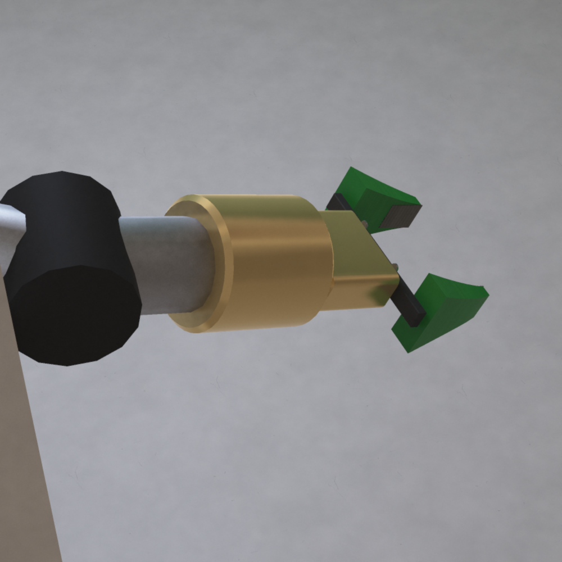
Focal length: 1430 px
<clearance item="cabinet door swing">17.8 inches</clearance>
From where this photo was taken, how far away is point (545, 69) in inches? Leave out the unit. 90.6
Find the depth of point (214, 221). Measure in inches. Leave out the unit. 27.4
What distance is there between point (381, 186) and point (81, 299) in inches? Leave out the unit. 9.5
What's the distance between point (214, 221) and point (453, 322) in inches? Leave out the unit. 6.5
